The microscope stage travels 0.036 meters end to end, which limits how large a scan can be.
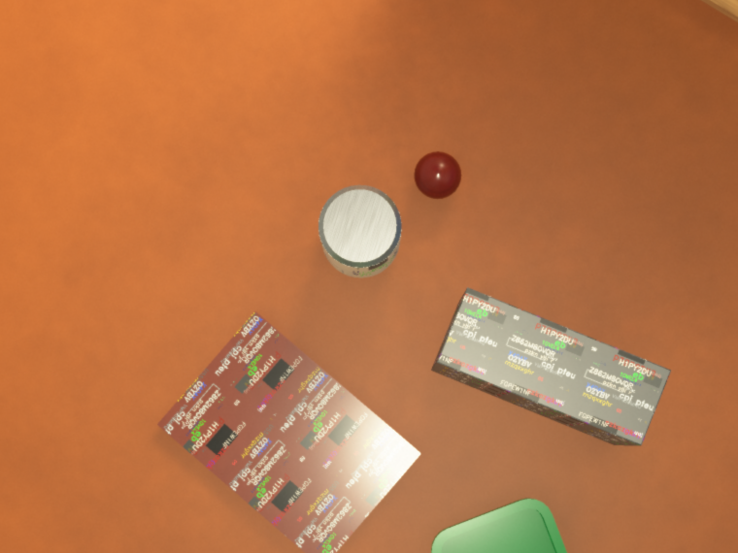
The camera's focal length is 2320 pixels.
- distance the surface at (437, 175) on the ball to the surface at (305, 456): 0.26 meters
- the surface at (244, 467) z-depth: 1.94 meters
